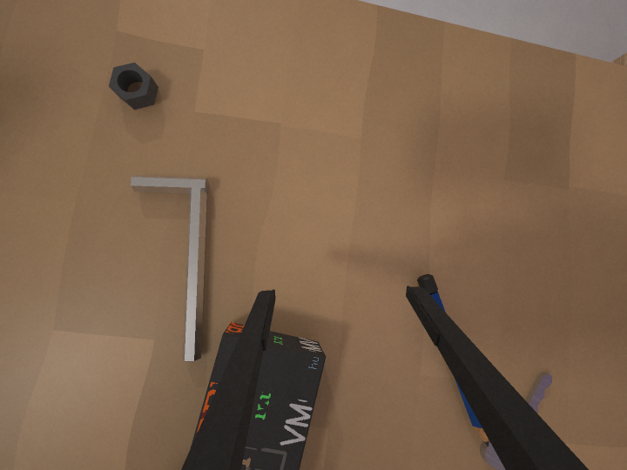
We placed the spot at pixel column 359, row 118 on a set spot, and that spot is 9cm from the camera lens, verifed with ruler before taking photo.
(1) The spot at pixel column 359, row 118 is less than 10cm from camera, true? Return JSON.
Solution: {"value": true}
